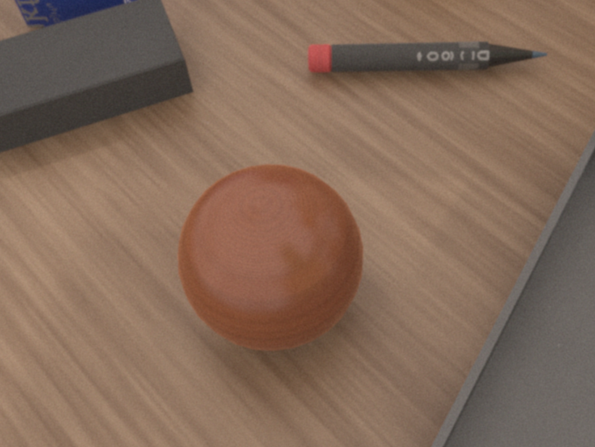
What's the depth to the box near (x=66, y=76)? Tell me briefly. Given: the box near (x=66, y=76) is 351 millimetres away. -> That's given as 351 millimetres.
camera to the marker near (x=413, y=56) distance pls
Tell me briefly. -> That's 360 millimetres.
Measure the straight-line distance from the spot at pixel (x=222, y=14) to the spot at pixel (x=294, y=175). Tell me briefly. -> Straight line: 180 millimetres.
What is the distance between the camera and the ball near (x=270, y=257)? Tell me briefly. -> It's 241 millimetres away.
